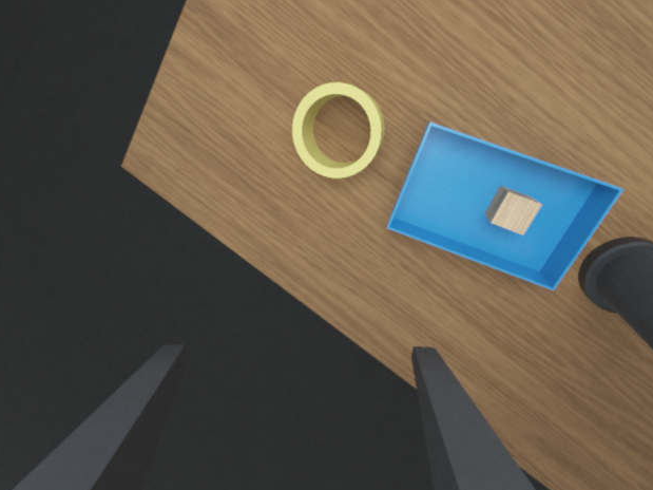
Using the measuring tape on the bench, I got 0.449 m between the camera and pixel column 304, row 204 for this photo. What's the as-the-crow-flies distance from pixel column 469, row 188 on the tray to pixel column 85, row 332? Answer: 2.176 m
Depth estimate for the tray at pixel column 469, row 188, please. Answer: 0.39 m
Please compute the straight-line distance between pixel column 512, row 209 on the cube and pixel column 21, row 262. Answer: 2.308 m
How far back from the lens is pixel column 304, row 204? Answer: 0.449 m
